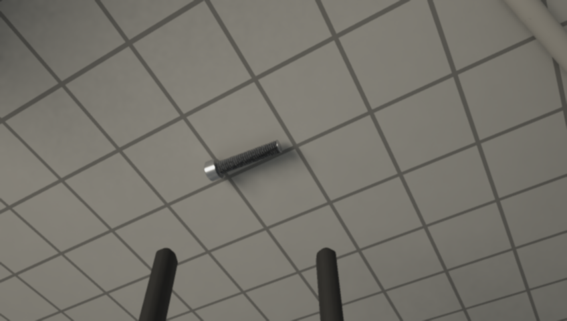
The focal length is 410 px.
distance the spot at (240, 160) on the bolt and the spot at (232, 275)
Around 80 millimetres, point to point.
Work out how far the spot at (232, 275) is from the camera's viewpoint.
Approximately 223 millimetres.
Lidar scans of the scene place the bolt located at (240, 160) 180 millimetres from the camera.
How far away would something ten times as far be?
It works out to 1800 millimetres.
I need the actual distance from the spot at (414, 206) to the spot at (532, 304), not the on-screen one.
I get 107 millimetres.
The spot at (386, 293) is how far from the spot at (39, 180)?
Straight line: 192 millimetres.
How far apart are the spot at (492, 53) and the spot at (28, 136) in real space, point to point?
I get 200 millimetres.
